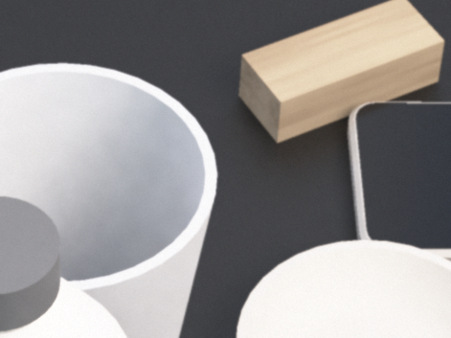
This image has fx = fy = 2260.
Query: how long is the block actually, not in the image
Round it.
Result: Approximately 7 centimetres
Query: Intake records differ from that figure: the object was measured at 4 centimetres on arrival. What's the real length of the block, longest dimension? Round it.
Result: 4 centimetres
